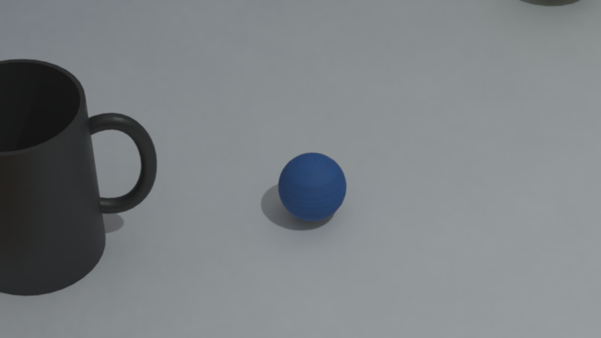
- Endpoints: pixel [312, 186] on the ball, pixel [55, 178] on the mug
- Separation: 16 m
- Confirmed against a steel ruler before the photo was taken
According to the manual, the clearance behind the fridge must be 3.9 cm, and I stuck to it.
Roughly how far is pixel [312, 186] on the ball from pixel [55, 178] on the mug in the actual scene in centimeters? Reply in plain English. That 16 m doesn't fit this picture. I'd estimate 16 cm.
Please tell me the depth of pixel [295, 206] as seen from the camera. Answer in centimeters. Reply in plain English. Looks like 87.7 cm.
